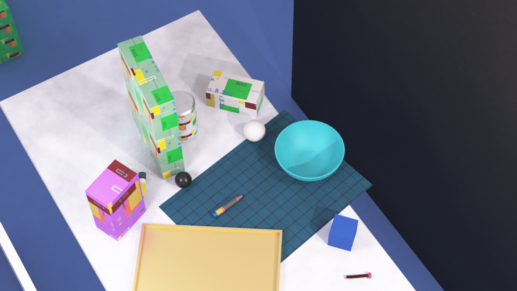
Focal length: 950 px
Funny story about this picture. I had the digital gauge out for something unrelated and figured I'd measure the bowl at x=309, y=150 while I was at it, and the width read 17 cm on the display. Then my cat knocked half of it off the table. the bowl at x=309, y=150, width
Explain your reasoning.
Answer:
Real span ≈ 17.0 cm (given)
There's nothing to calculate: the width is 17.0 cm.
